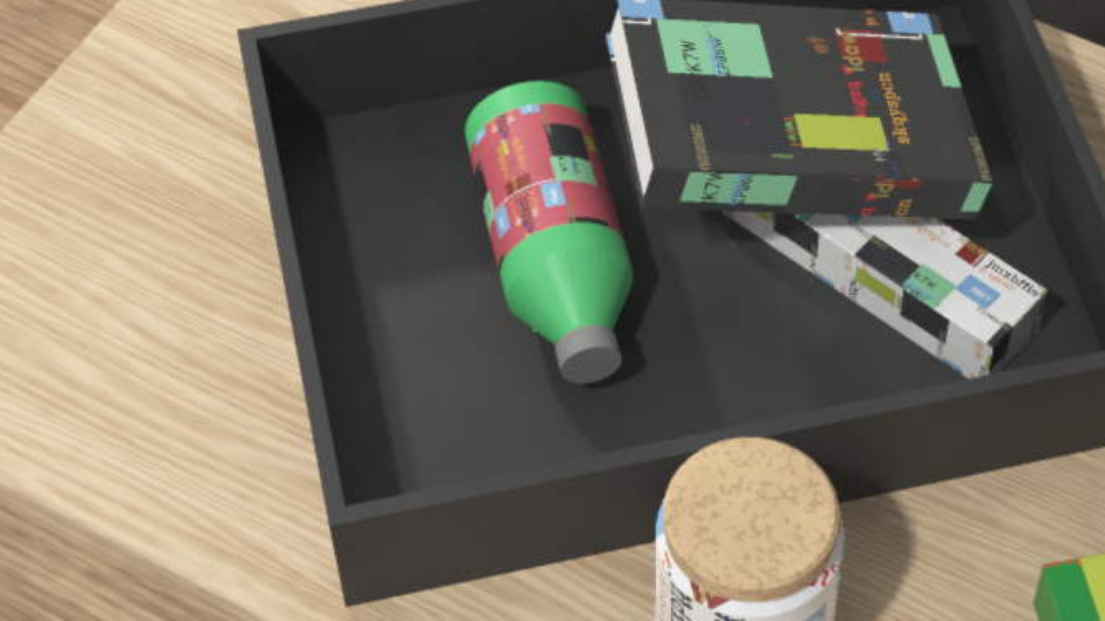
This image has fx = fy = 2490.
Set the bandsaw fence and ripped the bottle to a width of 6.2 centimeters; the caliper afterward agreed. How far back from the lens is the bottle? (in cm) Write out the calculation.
True size ≈ 6.2 cm (from the question)
Opposite edges: (494, 249), (615, 216)
Size in the image = √((615 - 494)² + (249 - 216)²) = 125 px
Distance = focal length × true size / size in the image = 2490 × 6.2 / 125 = 123.5 cm
